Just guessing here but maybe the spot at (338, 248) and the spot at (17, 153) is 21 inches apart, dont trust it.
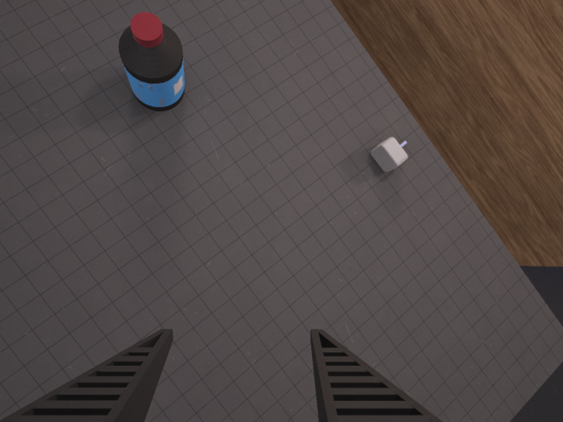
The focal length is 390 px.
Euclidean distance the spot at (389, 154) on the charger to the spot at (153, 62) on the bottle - 13 inches
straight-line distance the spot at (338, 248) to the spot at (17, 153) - 17 inches
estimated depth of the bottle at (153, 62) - 16 inches
